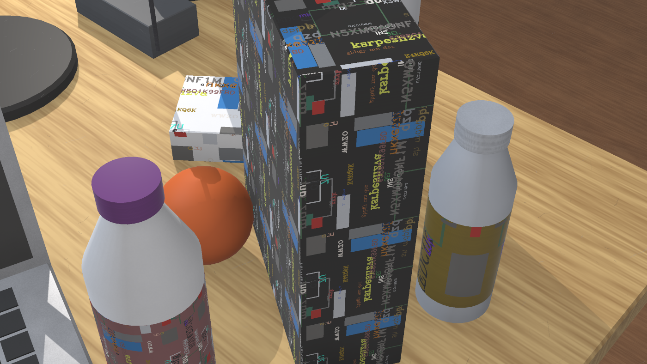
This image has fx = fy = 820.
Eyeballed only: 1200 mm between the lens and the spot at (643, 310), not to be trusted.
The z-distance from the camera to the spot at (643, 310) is 1622 mm.
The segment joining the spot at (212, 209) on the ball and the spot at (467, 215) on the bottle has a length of 156 mm.
